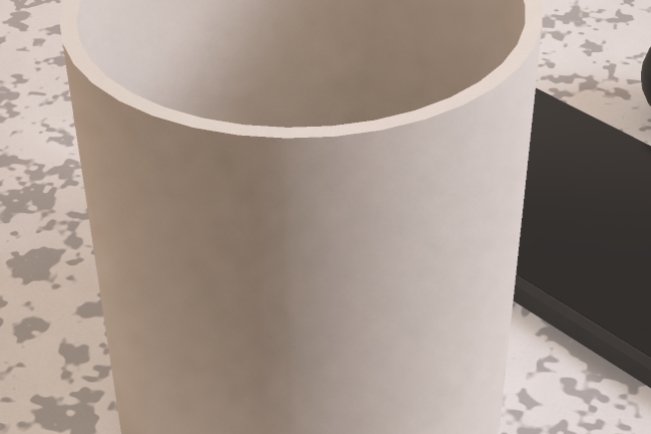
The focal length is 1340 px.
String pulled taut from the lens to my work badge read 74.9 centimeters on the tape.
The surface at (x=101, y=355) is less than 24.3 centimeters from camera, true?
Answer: no
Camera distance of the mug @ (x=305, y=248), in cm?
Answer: 22.3
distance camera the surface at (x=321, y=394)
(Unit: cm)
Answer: 24.4
